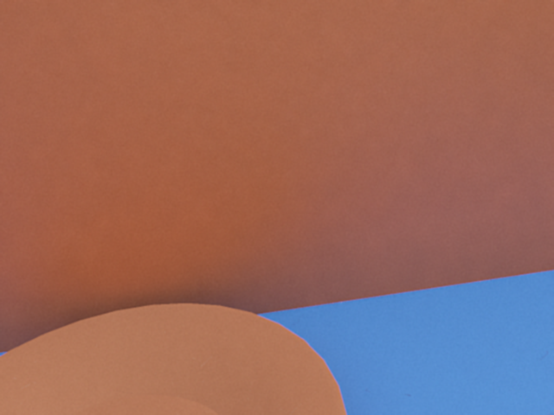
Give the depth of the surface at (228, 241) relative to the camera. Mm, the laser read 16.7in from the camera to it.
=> 16.7in
